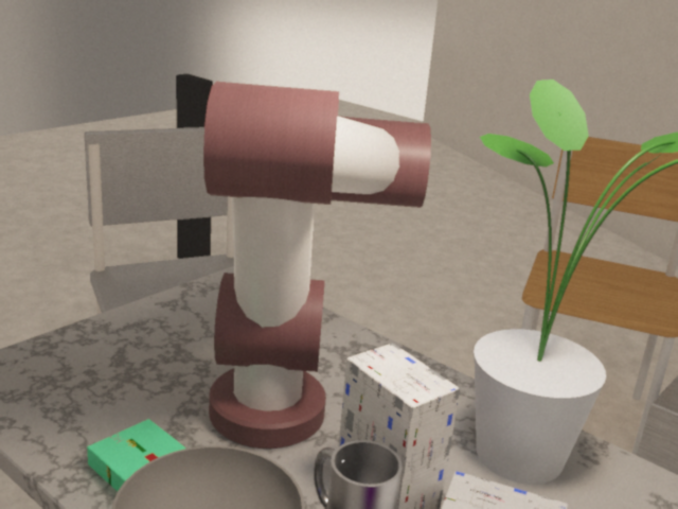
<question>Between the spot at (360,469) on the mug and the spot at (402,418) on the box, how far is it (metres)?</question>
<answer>0.071 metres</answer>
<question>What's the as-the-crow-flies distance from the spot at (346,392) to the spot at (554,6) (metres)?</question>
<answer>4.019 metres</answer>
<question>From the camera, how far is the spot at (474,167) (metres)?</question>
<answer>5.039 metres</answer>
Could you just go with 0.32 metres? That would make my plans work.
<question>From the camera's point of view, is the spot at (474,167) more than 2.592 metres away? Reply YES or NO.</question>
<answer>YES</answer>
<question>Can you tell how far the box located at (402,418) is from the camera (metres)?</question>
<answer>0.751 metres</answer>
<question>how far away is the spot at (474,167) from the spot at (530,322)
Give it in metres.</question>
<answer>2.91 metres</answer>
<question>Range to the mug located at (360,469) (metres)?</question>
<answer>0.773 metres</answer>
